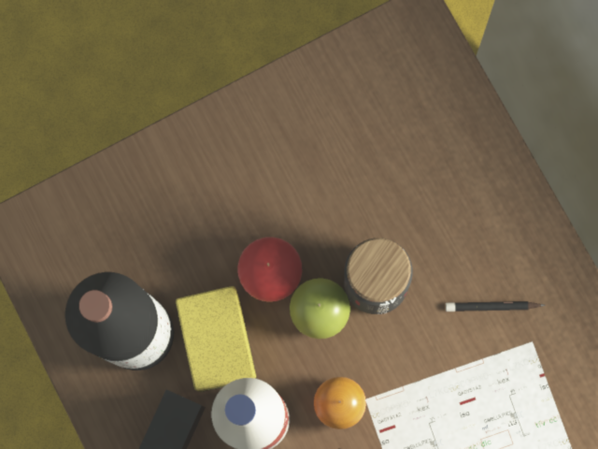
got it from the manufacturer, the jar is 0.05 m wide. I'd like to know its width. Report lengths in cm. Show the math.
True size ≈ 5.0 cm (as stated)
No estimate is needed, so the answer is 5.0 cm.
